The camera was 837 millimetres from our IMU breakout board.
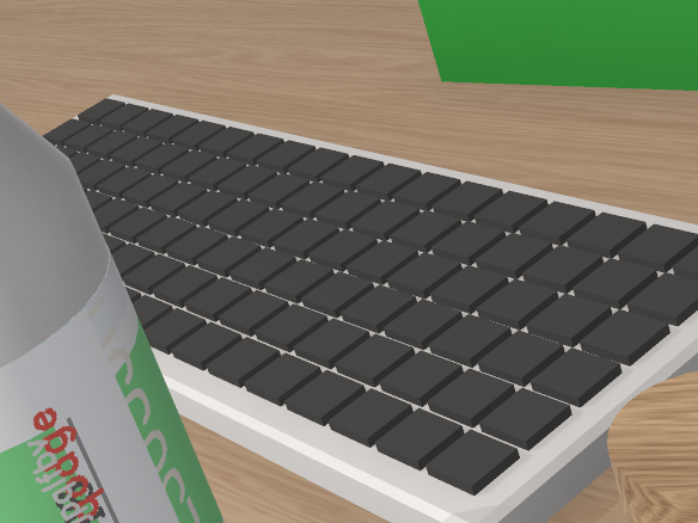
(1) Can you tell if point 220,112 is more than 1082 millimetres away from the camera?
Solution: No
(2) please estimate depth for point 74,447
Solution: 286 millimetres
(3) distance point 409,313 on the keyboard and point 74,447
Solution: 169 millimetres
